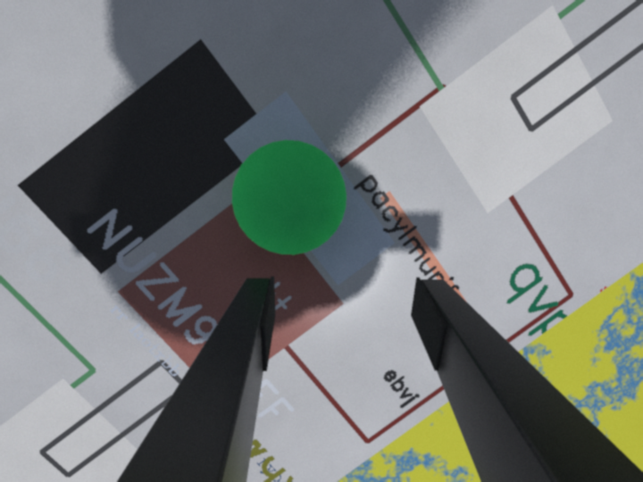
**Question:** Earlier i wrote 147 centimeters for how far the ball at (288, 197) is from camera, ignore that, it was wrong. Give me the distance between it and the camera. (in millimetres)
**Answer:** 107

